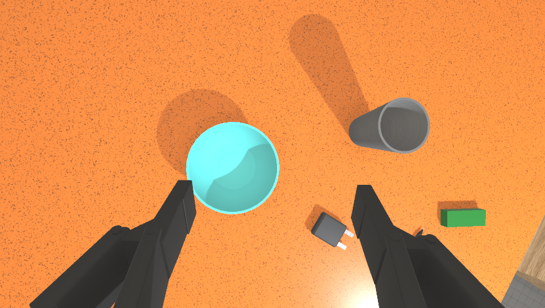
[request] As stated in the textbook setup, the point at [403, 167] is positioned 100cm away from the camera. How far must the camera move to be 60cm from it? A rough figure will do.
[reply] It works out to 40cm.
